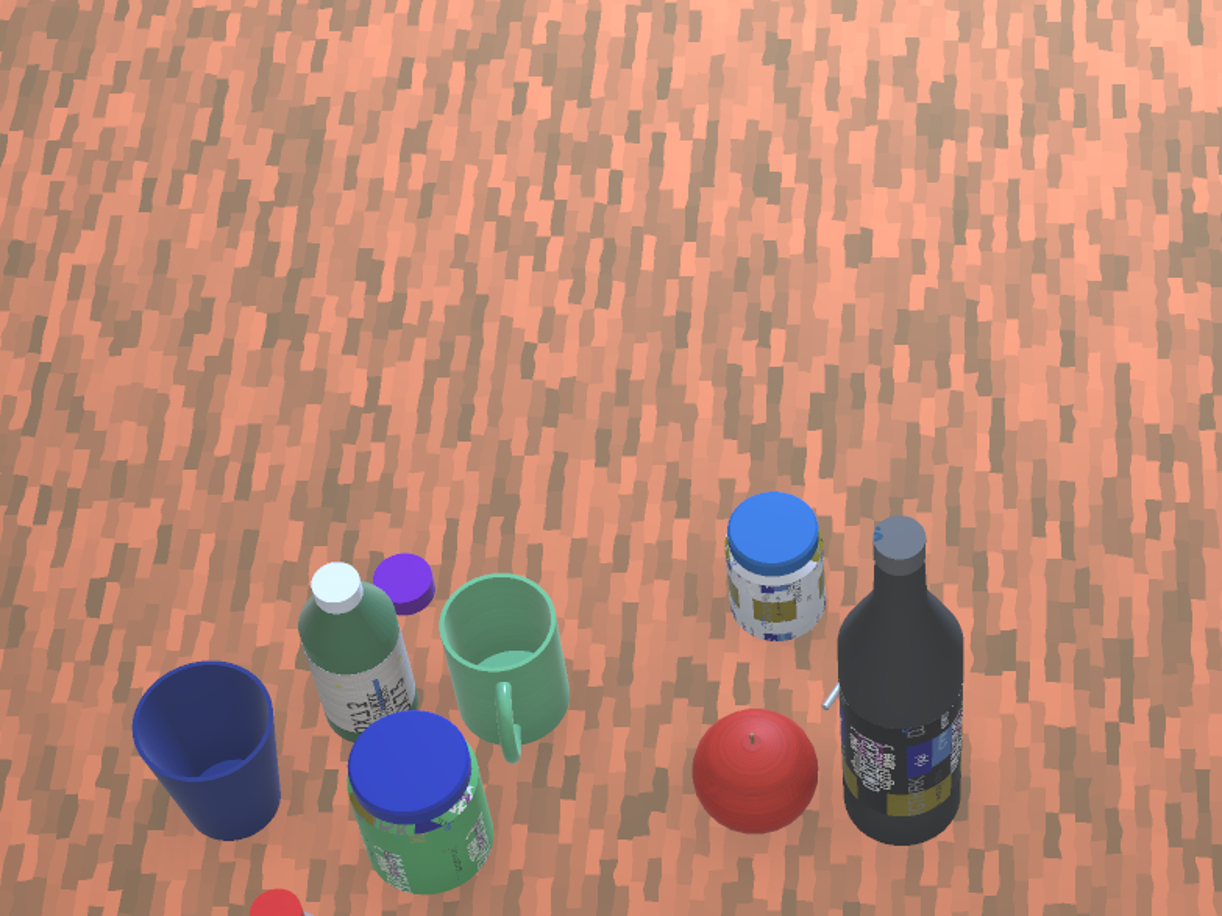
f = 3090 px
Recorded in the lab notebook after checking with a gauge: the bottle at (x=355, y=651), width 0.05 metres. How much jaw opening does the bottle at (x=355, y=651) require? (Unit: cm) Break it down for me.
Physical span ~ 5.0 cm (your figure)
No estimate is needed, so the answer is 5.0 cm.
